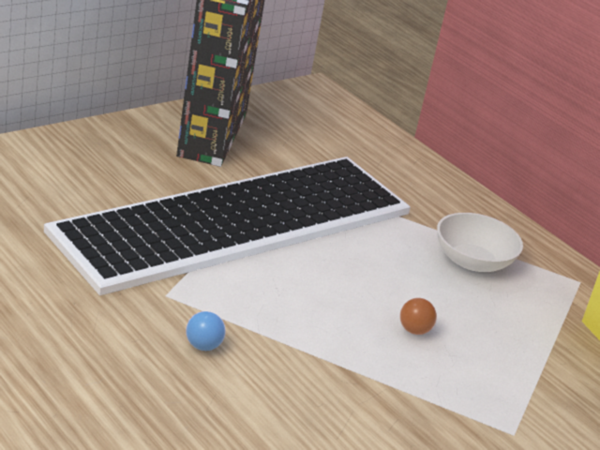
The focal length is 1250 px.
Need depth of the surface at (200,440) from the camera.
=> Roughly 115.7 cm.
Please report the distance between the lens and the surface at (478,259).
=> It's roughly 143.7 cm from the lens.
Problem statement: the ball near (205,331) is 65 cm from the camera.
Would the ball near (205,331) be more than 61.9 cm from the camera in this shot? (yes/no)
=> yes
